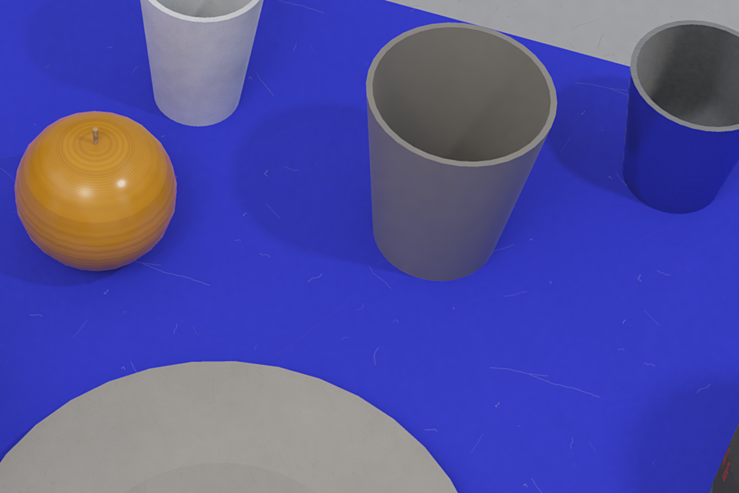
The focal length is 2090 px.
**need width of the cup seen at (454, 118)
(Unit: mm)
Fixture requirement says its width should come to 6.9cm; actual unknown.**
Around 85 mm.

